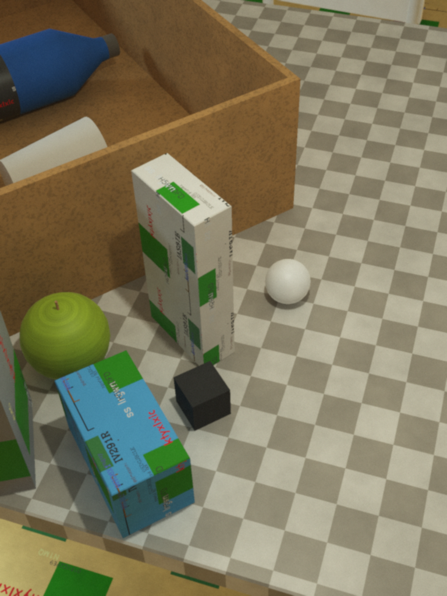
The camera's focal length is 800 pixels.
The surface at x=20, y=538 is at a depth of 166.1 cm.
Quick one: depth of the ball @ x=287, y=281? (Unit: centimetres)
78.9 cm
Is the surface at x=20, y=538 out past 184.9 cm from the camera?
no
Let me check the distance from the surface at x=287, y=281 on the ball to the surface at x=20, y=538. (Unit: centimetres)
112.2 cm
